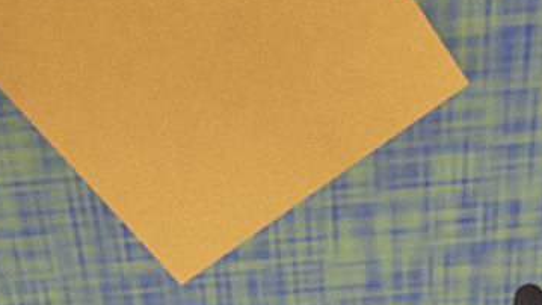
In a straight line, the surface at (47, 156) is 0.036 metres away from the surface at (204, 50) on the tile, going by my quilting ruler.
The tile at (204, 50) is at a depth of 0.107 metres.
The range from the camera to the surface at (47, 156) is 0.115 metres.
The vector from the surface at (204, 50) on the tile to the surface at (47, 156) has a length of 0.036 metres.
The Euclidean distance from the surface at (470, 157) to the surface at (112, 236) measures 0.07 metres.
